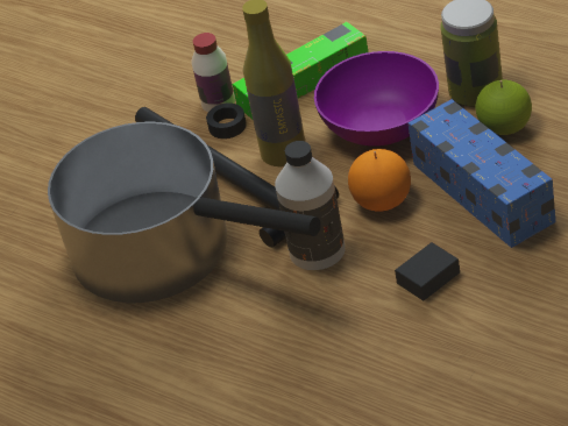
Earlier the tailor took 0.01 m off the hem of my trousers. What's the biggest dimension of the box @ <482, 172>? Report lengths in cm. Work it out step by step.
Depth ≈ 232.8 cm
Endpoints: (419, 117), (546, 226)
Size in pixels = √((546 - 419)² + (226 - 117)²) = 167 px
Focal length ≈ 1940 px
Physical size = depth · size in pixels / focal length = 232.8 · 167 / 1940 = 20.0 cm
